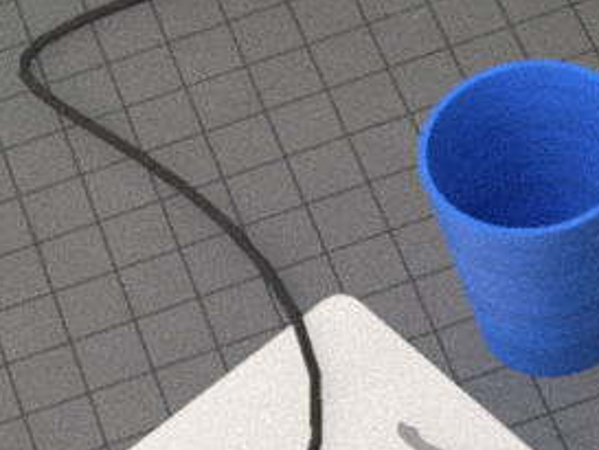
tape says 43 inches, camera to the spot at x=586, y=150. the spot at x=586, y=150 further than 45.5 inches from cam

No.

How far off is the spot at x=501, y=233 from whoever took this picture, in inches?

40.6 inches.

